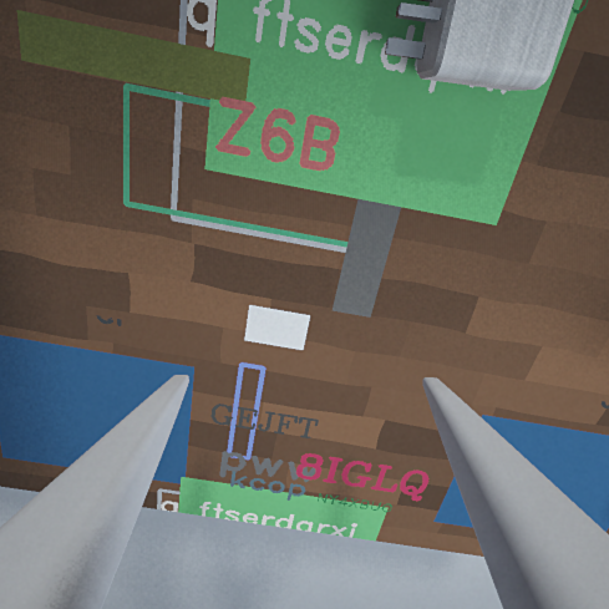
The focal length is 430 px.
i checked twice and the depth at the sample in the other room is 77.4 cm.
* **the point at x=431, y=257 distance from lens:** 24.9 cm.
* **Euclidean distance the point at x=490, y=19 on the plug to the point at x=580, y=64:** 7.4 cm.
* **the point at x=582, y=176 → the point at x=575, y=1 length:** 8 cm.
